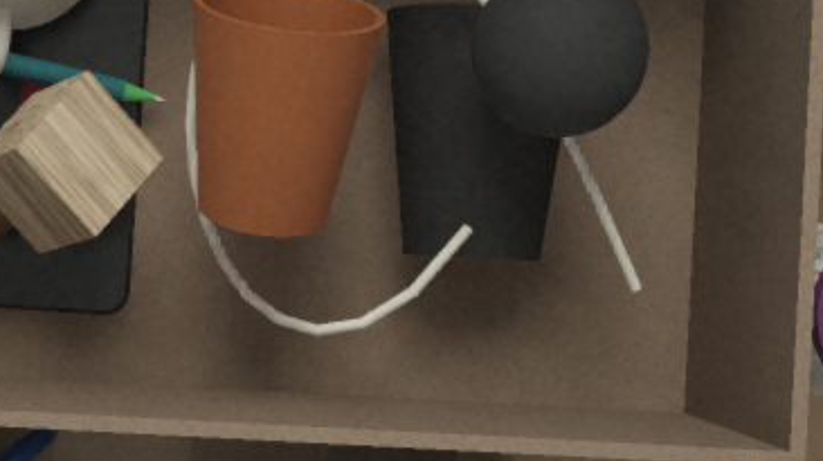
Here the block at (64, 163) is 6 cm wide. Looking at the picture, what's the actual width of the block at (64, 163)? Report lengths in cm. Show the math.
Physical span = 6.0 cm, as given
So the width is 6.0 cm.
